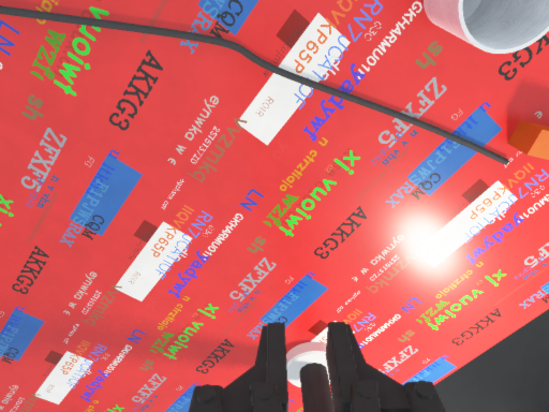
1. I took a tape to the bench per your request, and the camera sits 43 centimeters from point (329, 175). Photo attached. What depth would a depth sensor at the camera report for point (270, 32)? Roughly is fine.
Roughly 35 centimeters.
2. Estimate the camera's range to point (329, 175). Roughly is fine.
43 centimeters.
